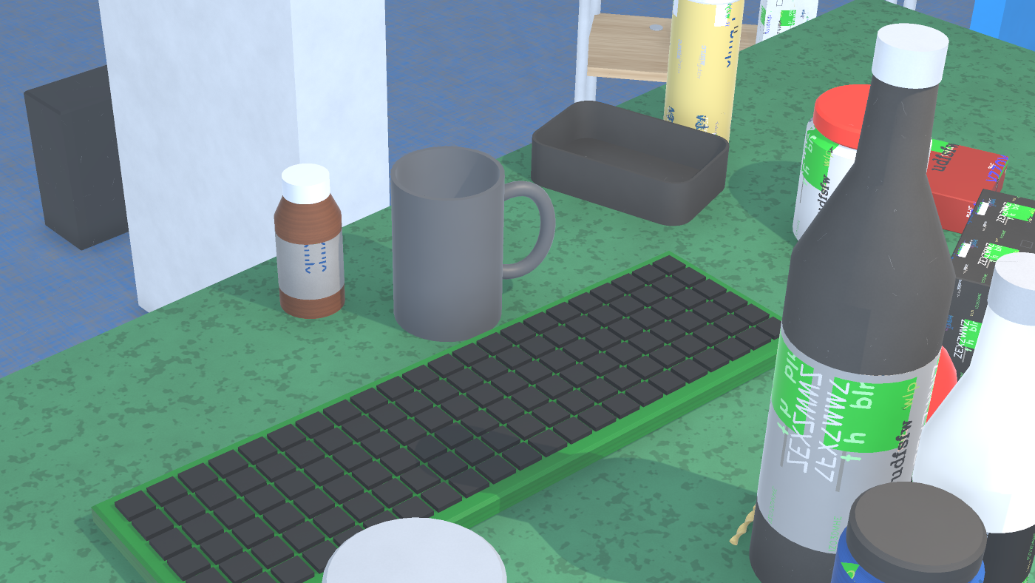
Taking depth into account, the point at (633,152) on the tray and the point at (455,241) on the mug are 11.8 inches apart.
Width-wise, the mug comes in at 4.3 inches.
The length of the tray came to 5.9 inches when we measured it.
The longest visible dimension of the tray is 5.9 inches.
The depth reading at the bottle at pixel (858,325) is 27.4 inches.
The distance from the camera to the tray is 47.5 inches.
